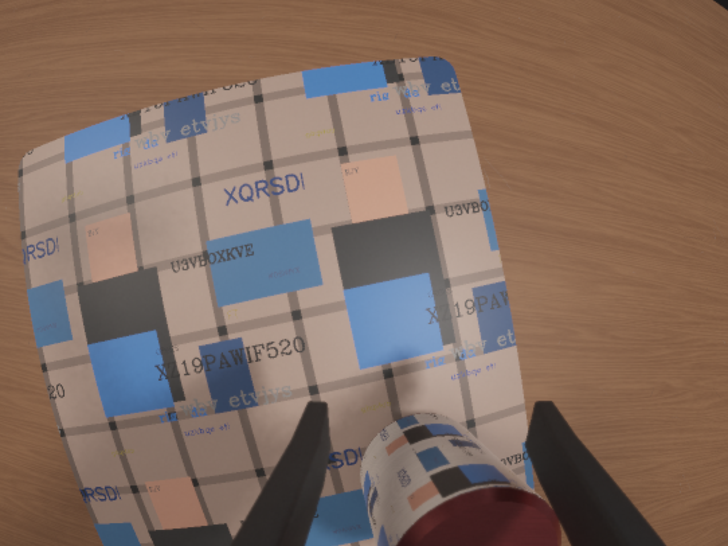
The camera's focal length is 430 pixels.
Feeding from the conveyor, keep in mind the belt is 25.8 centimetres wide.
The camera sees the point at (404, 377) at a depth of 24 centimetres.
